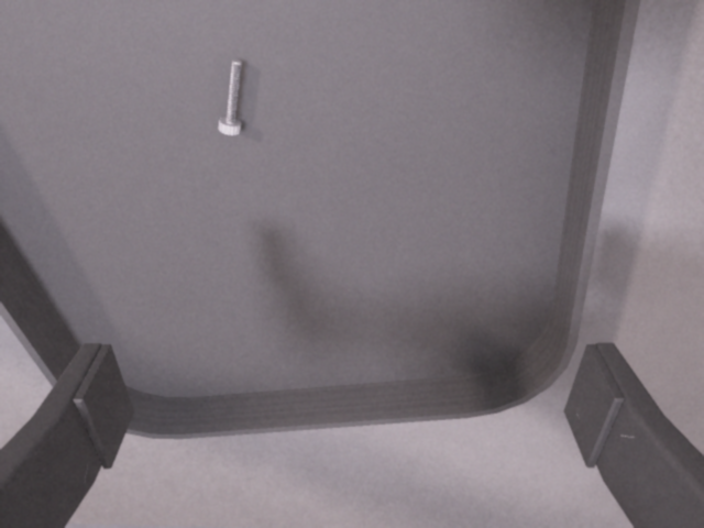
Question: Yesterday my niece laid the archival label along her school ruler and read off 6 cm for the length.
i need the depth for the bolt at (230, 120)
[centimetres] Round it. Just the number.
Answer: 18

